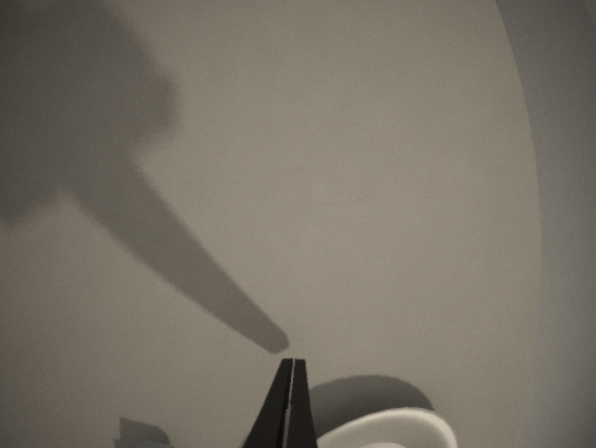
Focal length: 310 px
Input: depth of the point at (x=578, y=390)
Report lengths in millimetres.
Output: 1426 millimeters
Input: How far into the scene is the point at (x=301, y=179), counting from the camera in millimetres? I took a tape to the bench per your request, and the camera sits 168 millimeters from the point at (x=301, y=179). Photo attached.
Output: 168 millimeters
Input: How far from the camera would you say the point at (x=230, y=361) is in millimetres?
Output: 151 millimeters
